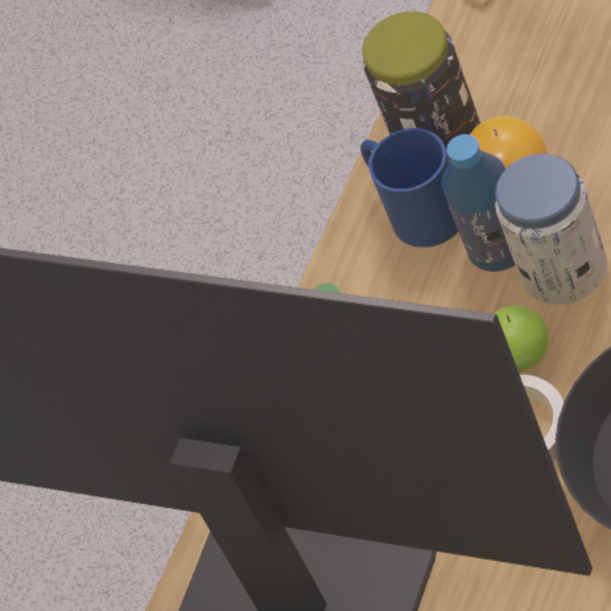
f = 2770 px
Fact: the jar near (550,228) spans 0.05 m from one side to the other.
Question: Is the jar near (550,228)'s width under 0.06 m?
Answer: Yep.

